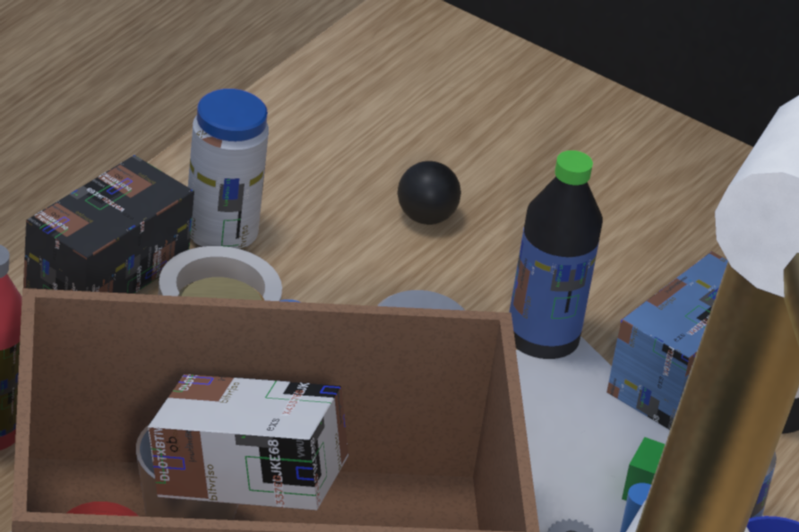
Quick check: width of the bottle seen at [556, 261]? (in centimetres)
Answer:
6 cm
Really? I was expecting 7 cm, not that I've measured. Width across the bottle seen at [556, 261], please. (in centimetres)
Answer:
6 cm
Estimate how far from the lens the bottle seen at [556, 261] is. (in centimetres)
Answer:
268 cm
